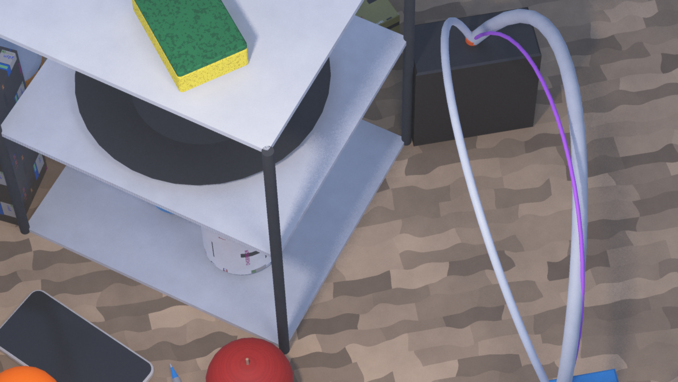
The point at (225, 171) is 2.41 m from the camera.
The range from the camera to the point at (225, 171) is 2.41 m.
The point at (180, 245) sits 2.64 m from the camera.
